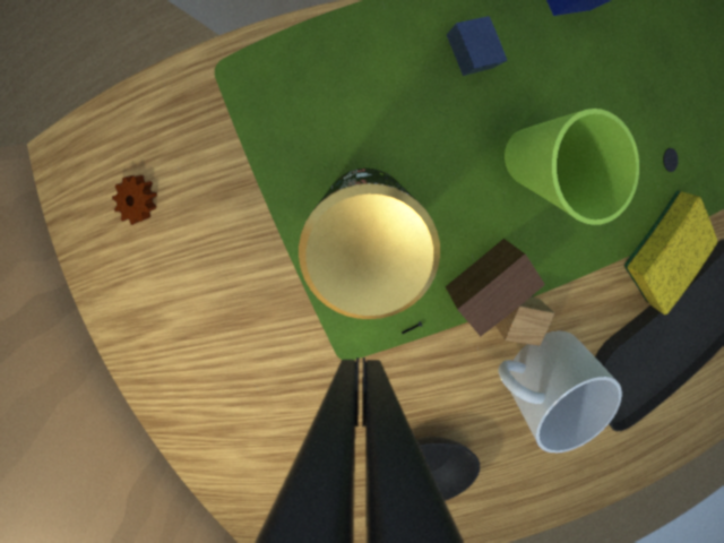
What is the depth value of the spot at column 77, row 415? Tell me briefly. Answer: Roughly 29 cm from the viewpoint.
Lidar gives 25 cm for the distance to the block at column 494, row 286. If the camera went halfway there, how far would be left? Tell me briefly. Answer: That comes to 12.5 cm.
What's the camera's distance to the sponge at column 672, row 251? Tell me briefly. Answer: Depth: 24.7 cm.
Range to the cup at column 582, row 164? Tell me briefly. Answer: It's 22.1 cm away.
